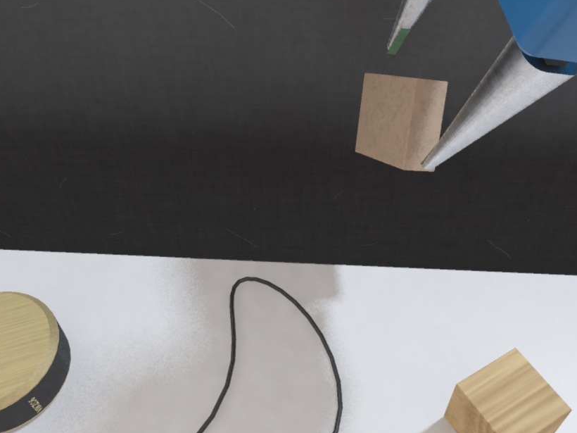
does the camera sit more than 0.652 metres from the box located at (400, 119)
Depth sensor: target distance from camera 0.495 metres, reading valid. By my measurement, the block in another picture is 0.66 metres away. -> no
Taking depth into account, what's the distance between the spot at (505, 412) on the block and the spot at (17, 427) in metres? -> 0.37 metres
